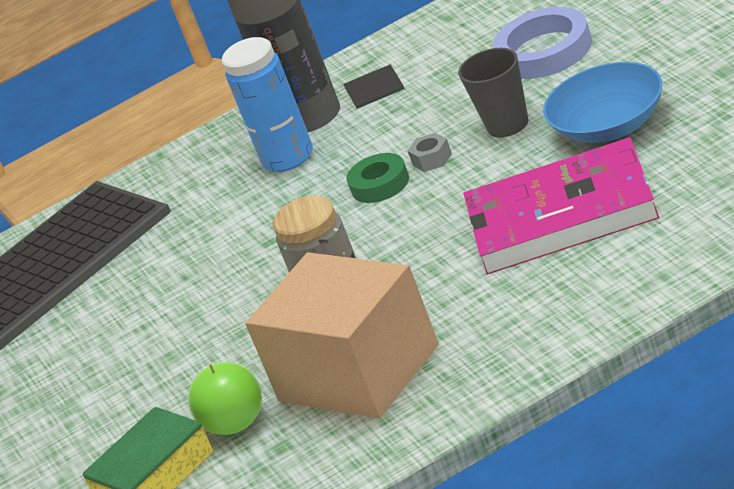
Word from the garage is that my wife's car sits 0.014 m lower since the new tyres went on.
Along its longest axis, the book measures 0.18 m.
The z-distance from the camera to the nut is 2.77 m.
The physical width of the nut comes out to 0.04 m.
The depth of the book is 2.6 m.
